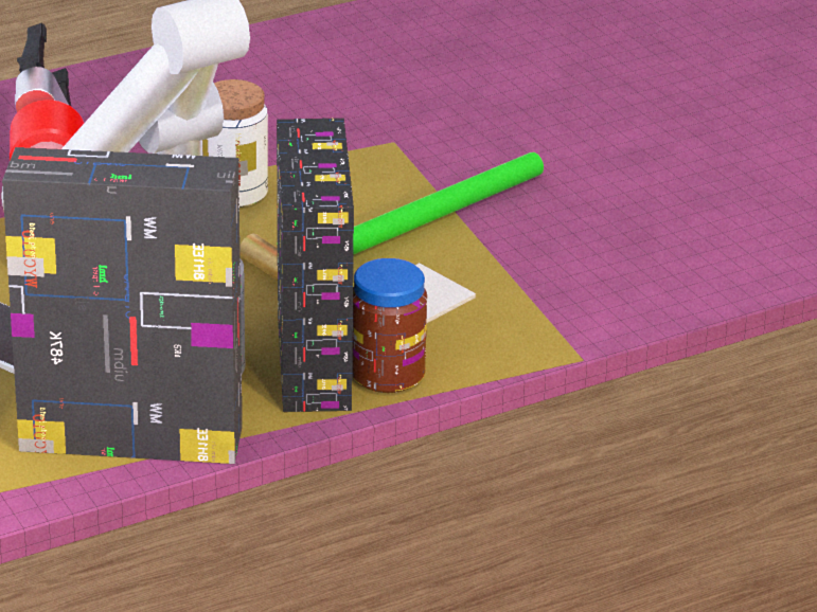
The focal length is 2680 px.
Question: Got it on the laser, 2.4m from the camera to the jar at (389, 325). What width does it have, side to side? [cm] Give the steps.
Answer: Distance from the camera ≈ 240.0 cm (from the question)
Edges: (353, 325), (426, 326)
Apparent size = √((426 - 353)² + (326 - 325)²) = 73 px
Physical size = distance from the camera × apparent size / focal length = 240.0 × 73 / 2680 = 6.5 cm
